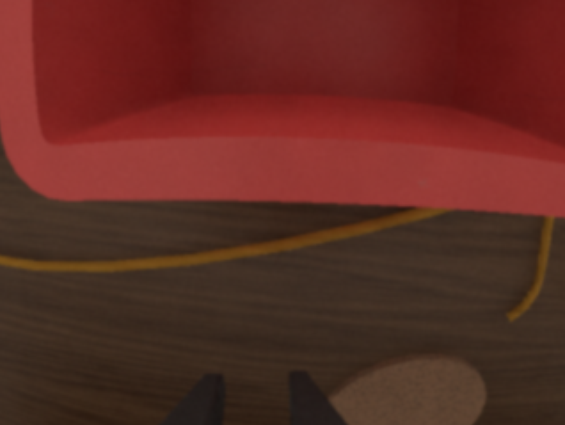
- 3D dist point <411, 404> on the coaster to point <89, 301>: 168mm.
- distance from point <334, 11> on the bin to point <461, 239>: 96mm.
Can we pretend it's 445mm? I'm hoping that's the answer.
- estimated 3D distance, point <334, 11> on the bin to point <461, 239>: 96mm.
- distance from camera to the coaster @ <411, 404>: 167mm.
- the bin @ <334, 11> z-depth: 106mm.
